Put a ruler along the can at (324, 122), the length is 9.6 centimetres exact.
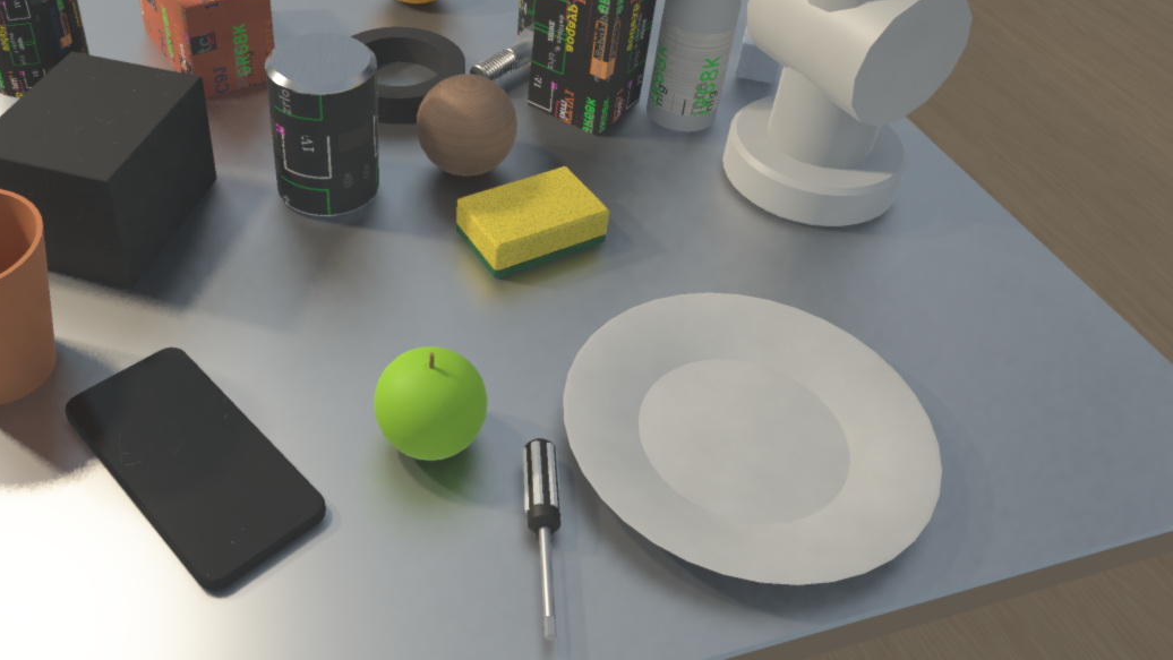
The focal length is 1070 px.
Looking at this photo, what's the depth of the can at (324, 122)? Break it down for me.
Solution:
True size ~ 9.6 cm (given)
Opposite edges: (320, 33), (325, 216)
Size in the image = sqrt((325 - 320)**2 + (216 - 33)**2) = 183 px
Depth = focal length * true size / size in the image = 1070 * 9.6 / 183 = 56.1 cm
